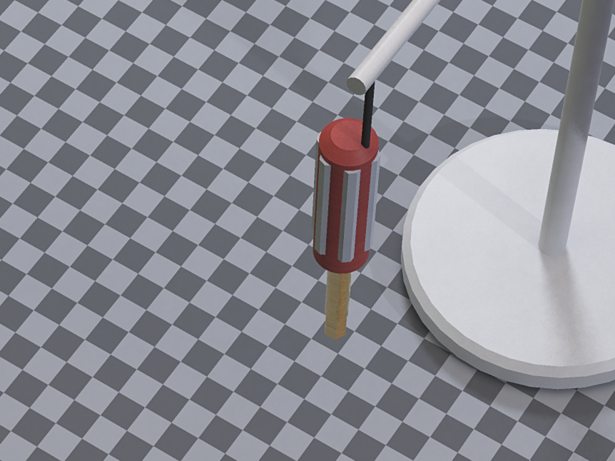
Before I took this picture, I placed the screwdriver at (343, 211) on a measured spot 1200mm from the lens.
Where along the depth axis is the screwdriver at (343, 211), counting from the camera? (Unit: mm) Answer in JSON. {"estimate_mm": 1200}
